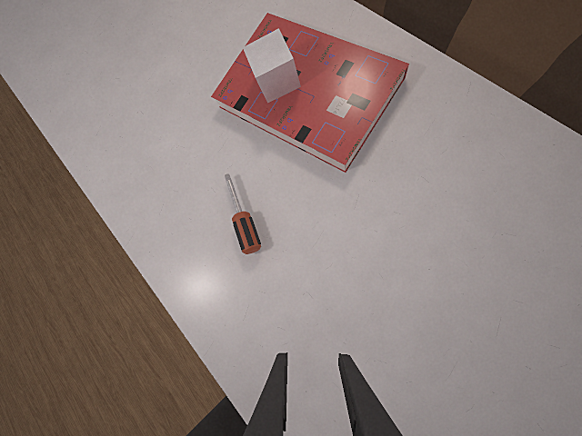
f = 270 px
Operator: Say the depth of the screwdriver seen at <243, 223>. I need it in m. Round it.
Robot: 0.34
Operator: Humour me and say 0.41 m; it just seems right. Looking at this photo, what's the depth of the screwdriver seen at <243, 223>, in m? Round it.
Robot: 0.34
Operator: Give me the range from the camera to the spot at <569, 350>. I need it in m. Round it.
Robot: 0.27
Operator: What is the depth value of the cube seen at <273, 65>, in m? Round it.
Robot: 0.32
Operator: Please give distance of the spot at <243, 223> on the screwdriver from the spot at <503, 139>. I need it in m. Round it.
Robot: 0.33
